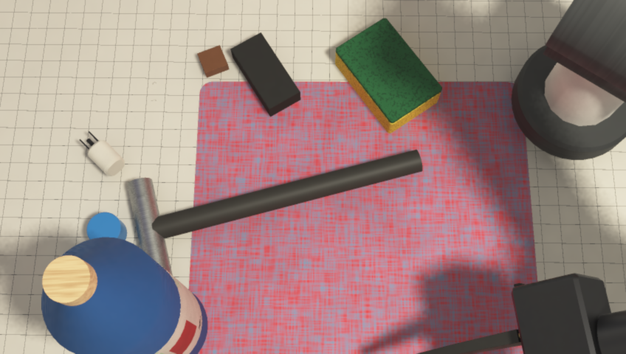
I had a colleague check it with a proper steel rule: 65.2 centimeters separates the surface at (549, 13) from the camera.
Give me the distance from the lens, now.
65.2 centimeters
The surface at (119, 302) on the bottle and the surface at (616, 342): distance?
26 centimeters
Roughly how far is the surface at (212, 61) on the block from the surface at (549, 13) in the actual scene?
29.8 centimeters
